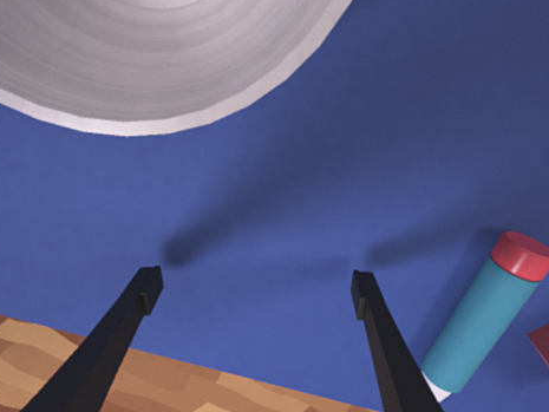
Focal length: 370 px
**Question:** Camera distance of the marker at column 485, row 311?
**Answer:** It's about 129 millimetres away.

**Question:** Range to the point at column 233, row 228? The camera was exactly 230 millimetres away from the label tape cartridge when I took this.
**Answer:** Maybe 134 millimetres.

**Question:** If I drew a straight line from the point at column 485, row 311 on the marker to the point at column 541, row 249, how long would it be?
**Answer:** Roughly 28 millimetres.

